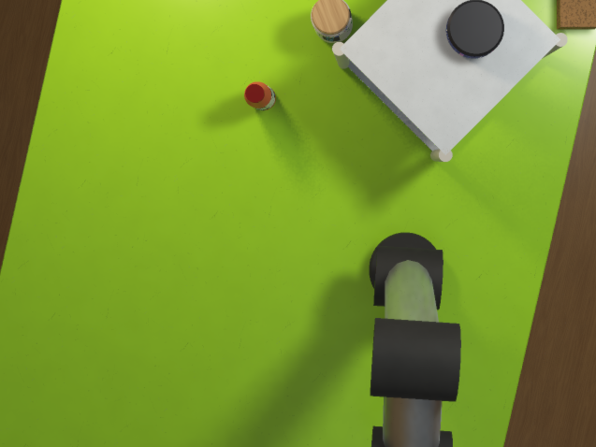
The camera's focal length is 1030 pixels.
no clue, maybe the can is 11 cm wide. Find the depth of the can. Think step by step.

Physical size ≈ 8.7 cm
Endpoints: (454, 49), (495, 8)
Size in the image = √((495 - 454)² + (49 - 8)²) = 58 px
Distance from the camera = focal length · physical size / size in the image = 1030 · 8.7 / 58 = 154.5 cm
